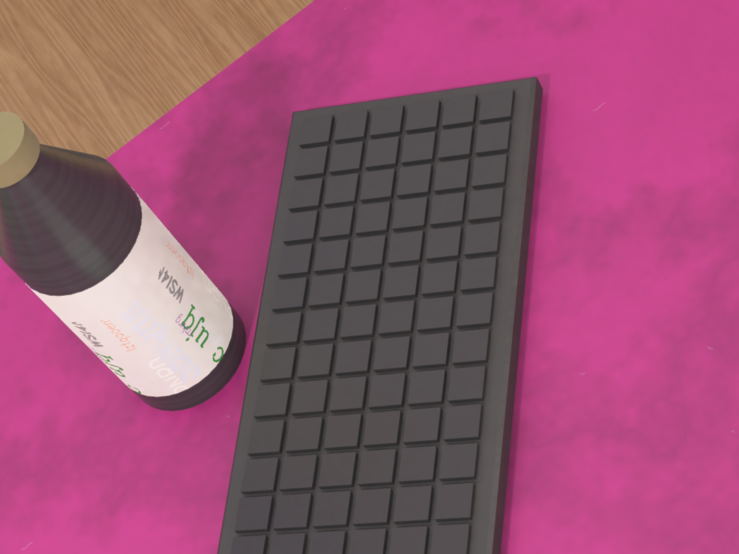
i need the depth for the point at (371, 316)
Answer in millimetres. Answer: Approximately 904 mm.
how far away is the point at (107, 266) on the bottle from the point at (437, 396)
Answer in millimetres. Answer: Straight line: 155 mm.
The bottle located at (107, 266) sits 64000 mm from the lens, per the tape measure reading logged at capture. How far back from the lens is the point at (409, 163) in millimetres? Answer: The depth is 946 mm.
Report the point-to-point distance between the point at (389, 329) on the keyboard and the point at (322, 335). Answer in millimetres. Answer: ~34 mm
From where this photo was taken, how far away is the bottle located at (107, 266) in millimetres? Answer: That 64000 mm doesn't fit this picture. I'd estimate 849 mm.
